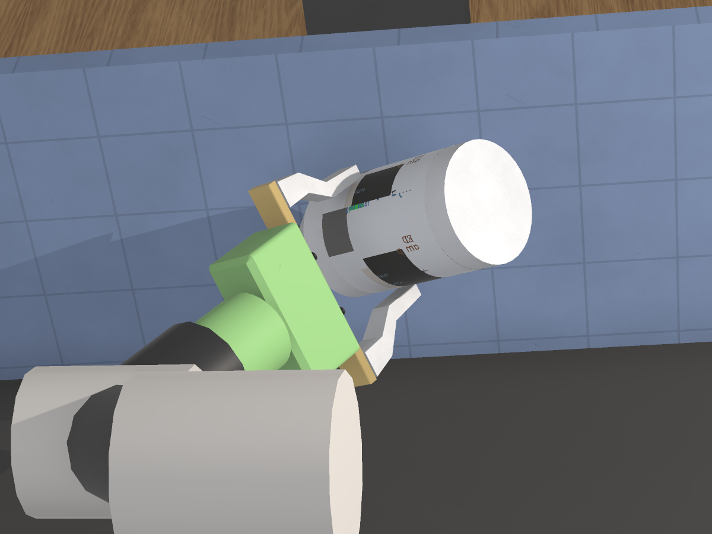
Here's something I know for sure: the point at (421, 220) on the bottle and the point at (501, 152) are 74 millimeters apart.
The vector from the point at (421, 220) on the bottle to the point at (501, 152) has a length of 74 millimeters.
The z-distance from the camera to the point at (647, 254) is 1348 millimeters.
